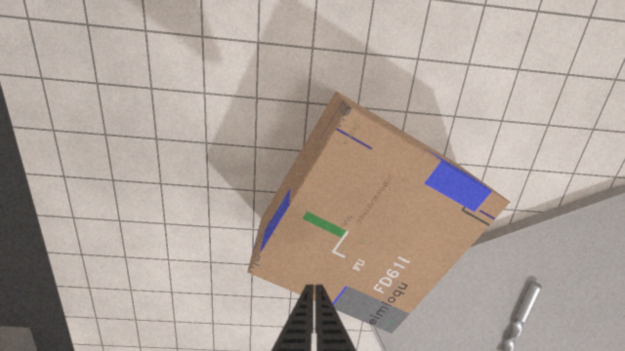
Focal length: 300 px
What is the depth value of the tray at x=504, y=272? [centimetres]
Around 28.6 centimeters.
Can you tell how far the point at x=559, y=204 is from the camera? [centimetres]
Around 26.3 centimeters.
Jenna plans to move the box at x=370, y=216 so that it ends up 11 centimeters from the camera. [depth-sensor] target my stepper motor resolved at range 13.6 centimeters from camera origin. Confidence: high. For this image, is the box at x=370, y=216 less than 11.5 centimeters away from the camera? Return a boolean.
False
